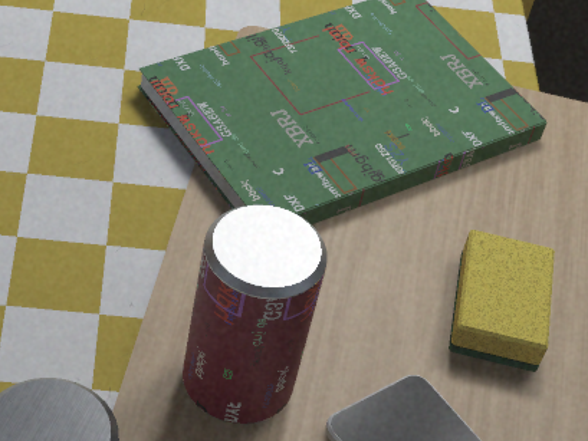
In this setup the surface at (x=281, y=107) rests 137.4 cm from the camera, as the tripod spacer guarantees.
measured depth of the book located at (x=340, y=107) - 138.7 cm
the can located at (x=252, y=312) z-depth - 103.4 cm
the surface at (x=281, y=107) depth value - 137.4 cm
